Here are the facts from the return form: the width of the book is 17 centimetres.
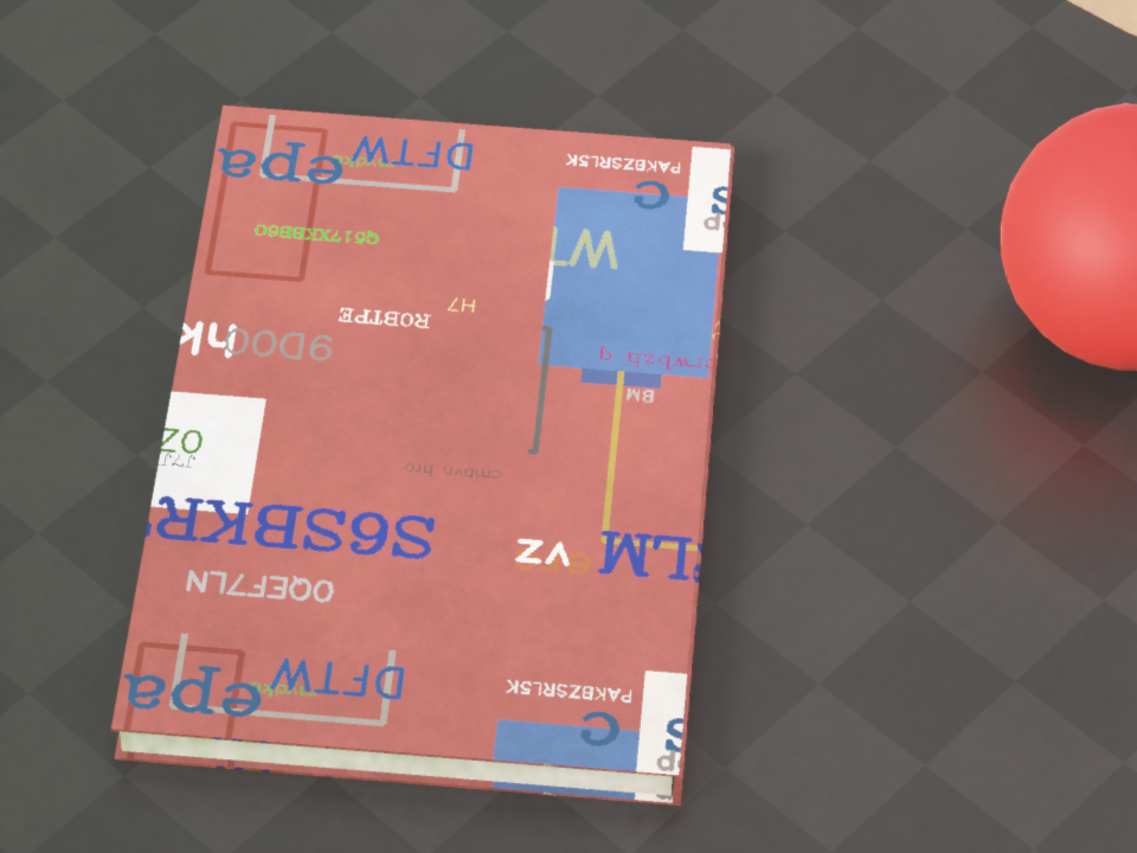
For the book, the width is 17 centimetres.
